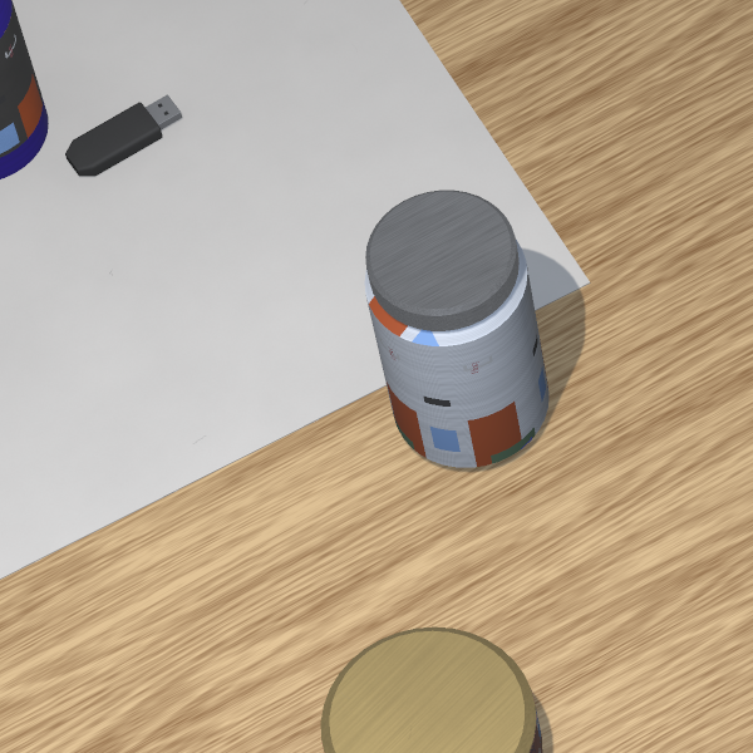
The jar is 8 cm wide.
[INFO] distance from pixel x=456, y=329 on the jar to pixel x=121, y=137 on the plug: 32 cm
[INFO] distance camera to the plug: 256 cm
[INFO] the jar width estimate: 8 cm
